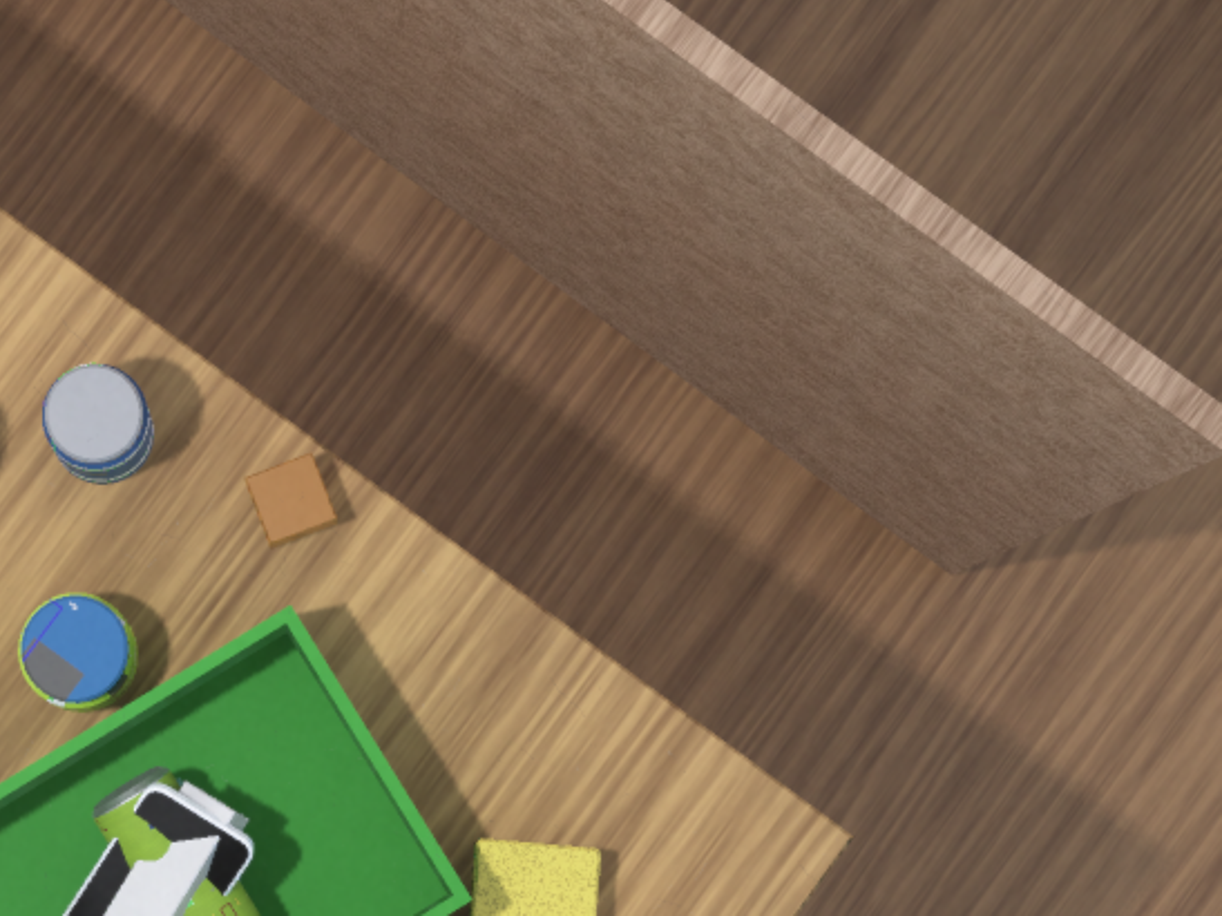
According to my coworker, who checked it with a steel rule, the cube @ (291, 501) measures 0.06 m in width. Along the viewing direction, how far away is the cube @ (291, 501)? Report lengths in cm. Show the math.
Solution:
Actual span ≈ 6.0 cm (from the question)
Opposite edges: (257, 513), (326, 487)
Span in the image = √((326 − 257)² + (513 − 487)²) = 74 px
Focal length ≈ 4850 px
Depth = focal length × actual span / span in the image = 4850 × 6.0 / 74 = 393.2 cm
